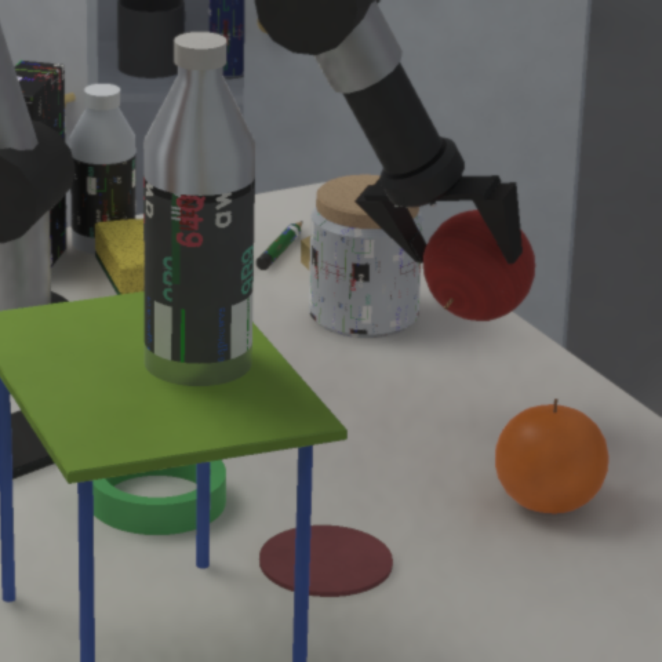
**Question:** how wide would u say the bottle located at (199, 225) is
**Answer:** approx. 0.06 m

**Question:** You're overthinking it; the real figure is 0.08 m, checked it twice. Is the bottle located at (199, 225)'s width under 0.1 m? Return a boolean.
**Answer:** true

